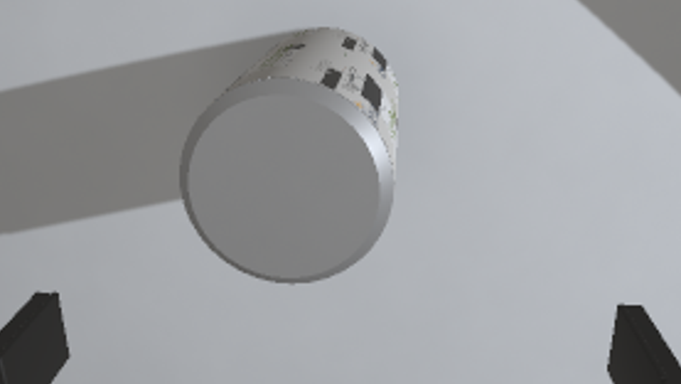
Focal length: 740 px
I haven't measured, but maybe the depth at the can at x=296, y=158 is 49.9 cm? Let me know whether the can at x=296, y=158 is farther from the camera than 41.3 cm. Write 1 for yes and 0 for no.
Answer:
0
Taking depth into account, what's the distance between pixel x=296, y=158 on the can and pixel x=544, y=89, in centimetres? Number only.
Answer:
15.5
